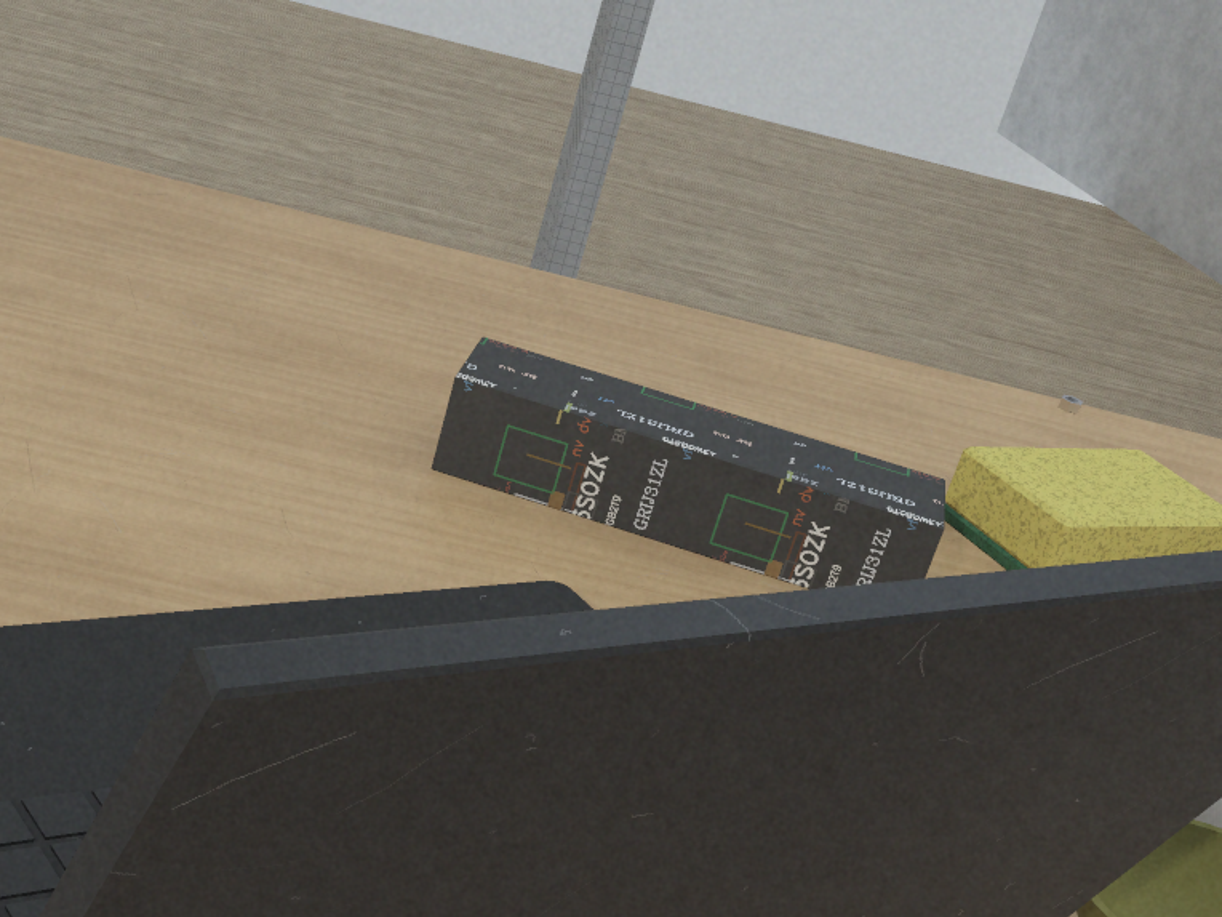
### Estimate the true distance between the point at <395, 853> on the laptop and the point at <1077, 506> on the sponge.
roughly 55.4 cm

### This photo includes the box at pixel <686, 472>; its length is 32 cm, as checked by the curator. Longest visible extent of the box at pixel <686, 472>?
32 cm

